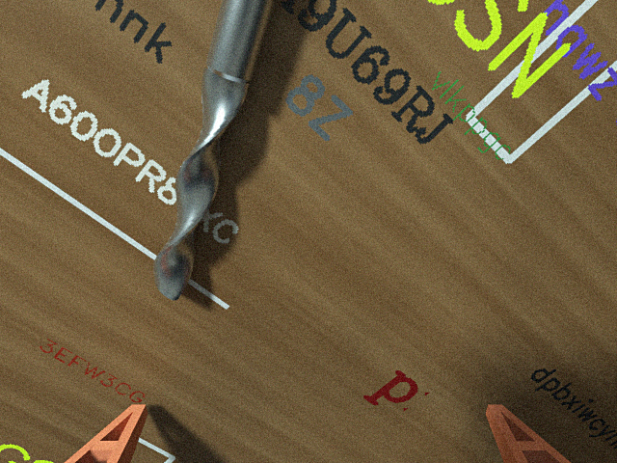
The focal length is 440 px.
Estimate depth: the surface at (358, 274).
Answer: Maybe 0.118 meters.
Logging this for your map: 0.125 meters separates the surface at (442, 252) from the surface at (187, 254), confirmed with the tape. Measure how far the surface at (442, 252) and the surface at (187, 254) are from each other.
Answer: 0.125 meters
